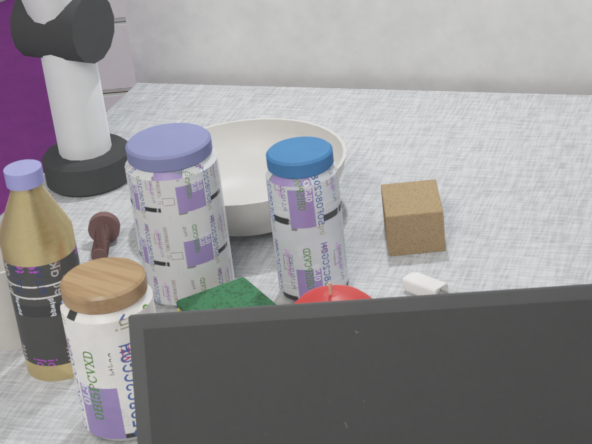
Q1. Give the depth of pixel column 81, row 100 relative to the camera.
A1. 1.514m.

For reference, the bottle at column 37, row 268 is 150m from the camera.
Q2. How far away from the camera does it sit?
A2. It looks closer to 1.187m, so I'd double-check that 150m.

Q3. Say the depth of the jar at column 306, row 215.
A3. 1.257m.

